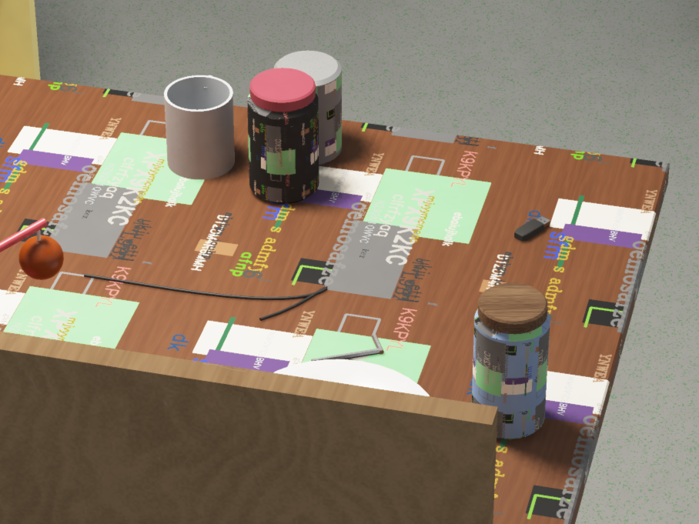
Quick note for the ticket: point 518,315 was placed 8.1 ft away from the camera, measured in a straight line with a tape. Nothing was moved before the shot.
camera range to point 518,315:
8.1 ft
